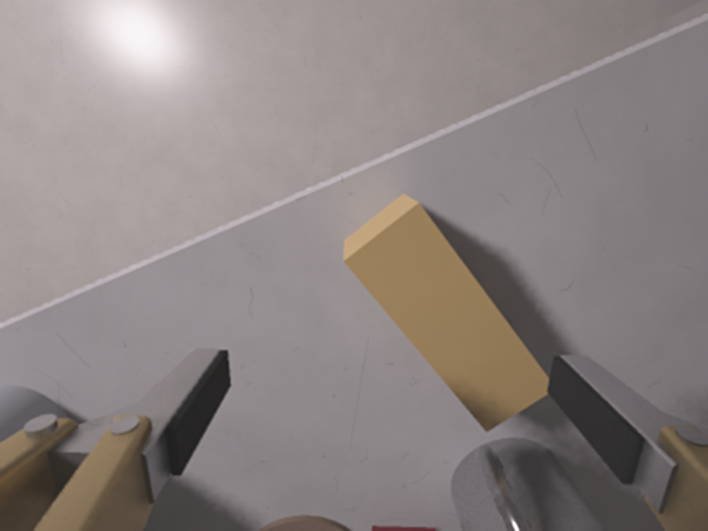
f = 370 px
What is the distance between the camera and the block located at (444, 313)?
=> That's 0.163 m.
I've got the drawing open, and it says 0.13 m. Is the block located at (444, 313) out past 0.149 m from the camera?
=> No
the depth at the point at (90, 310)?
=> 0.164 m from the camera.
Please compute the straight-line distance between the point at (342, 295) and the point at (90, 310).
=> I get 0.113 m.
